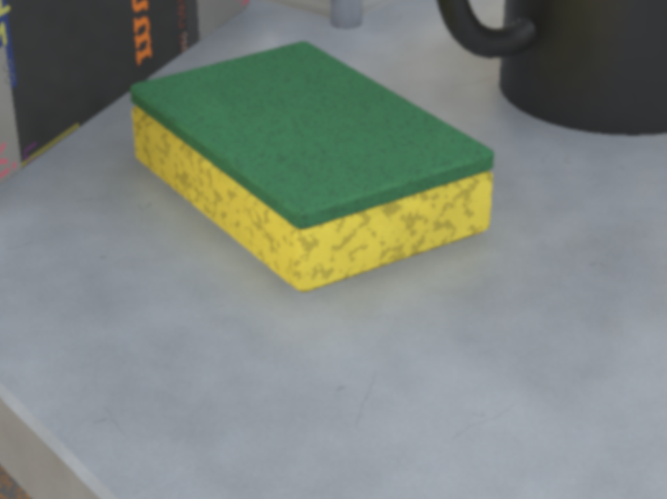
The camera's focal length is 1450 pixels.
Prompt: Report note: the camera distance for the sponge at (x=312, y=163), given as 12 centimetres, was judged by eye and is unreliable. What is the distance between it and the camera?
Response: 40.8 centimetres

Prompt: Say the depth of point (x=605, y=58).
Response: 47 centimetres

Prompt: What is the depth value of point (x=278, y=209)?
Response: 39.1 centimetres

